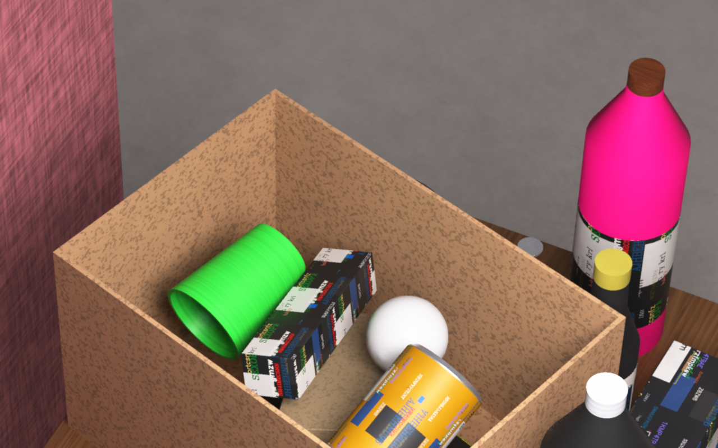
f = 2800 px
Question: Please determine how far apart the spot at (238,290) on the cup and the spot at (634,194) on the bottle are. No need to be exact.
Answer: 0.3m

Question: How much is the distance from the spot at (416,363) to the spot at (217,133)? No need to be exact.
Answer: 0.3m

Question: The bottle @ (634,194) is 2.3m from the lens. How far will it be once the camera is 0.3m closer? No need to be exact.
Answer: 2m

